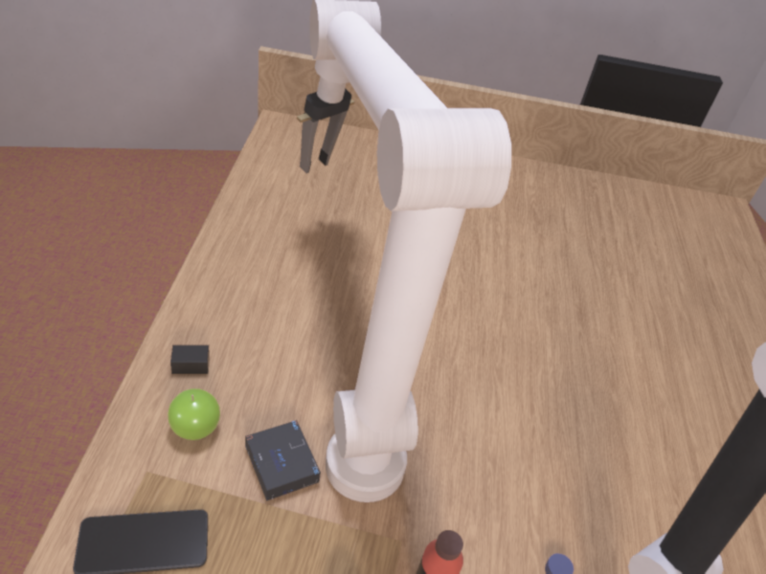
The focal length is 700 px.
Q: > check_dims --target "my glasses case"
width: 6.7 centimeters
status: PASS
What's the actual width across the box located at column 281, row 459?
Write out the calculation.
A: Distance ≈ 94.2 cm
Opposite edges: (255, 469), (309, 448)
Size in the image = √((309 − 255)² + (469 − 448)²) = 58 px
True size = distance × size in the image / focal length = 94.2 × 58 / 700 = 7.8 cm
